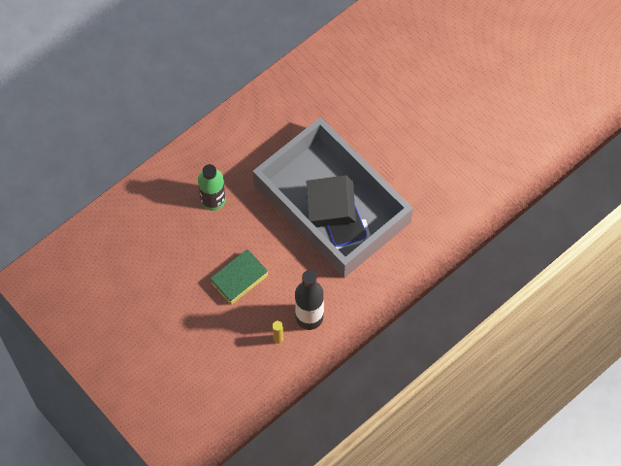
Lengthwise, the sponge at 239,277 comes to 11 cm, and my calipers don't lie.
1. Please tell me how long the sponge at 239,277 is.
The overall length of the sponge at 239,277 works out to 11 cm.
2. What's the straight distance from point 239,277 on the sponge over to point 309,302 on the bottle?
The straight-line distance between point 239,277 on the sponge and point 309,302 on the bottle is 23 cm.
